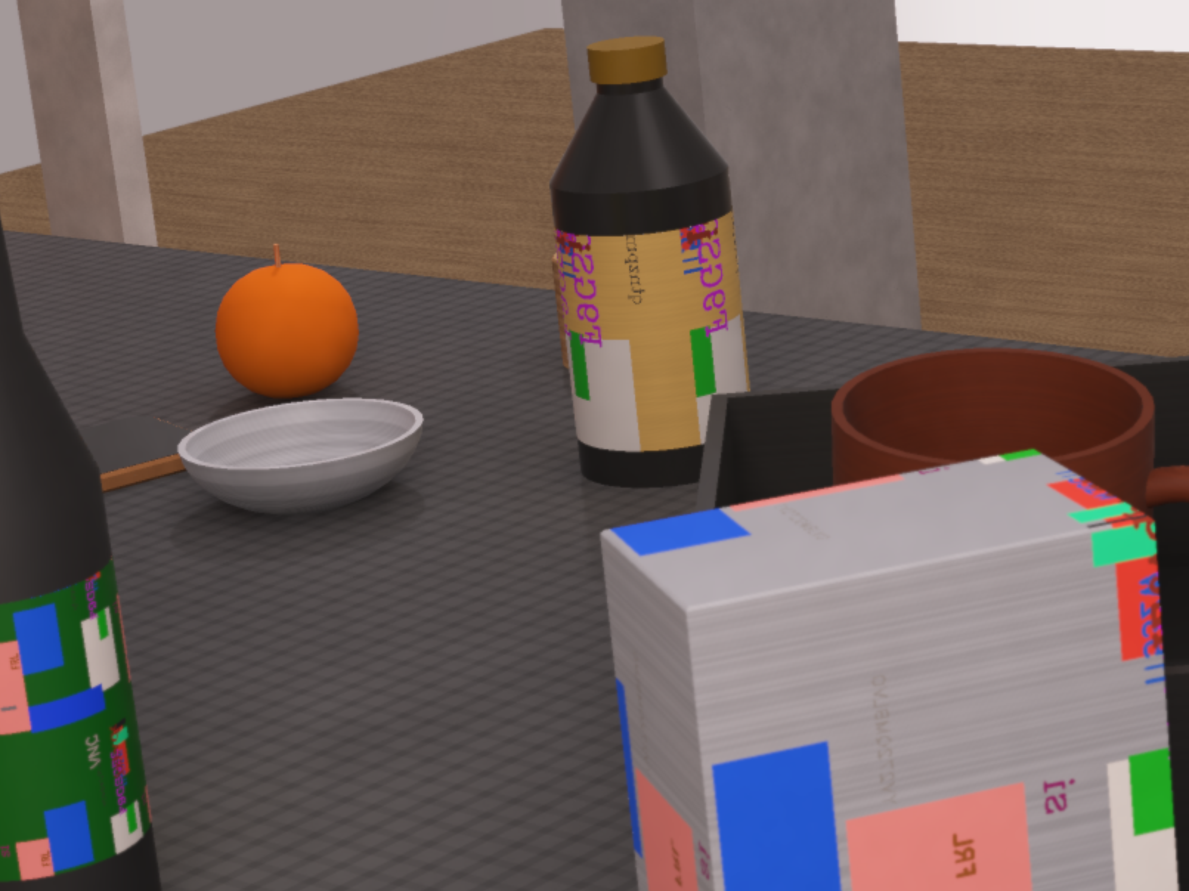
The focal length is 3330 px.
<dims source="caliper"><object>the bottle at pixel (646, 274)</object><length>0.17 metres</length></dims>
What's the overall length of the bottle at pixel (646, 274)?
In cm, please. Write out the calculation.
Real size = 17.0 cm (your figure)
Answer: 17.0 cm
